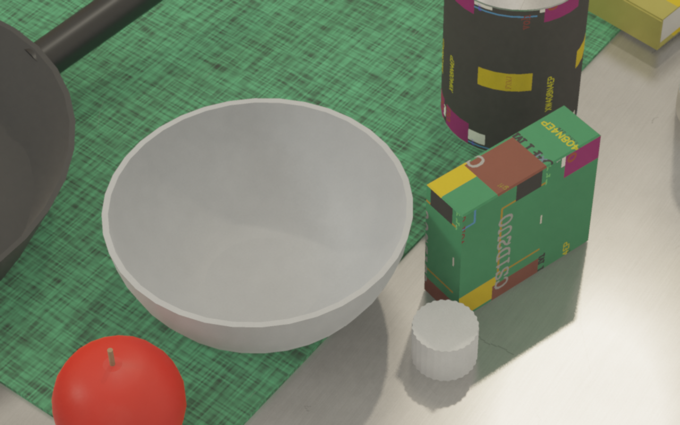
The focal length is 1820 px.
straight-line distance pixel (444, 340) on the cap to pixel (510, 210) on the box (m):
0.069
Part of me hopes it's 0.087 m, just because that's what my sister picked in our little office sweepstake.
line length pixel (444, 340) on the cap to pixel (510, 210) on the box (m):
0.069
